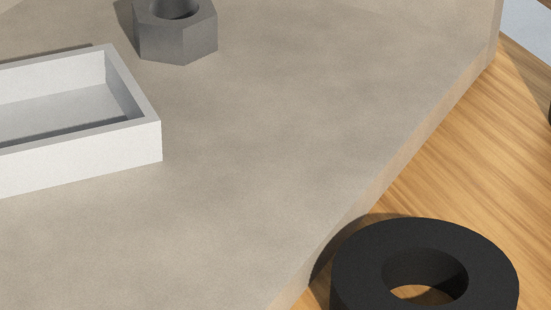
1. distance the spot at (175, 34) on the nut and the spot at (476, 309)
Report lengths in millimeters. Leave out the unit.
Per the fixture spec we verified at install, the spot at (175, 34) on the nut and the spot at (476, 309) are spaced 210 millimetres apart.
210
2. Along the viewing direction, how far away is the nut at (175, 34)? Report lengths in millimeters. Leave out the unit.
527
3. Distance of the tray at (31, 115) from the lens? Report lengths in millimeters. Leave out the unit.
493
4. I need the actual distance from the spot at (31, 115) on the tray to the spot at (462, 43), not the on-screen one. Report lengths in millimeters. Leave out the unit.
218
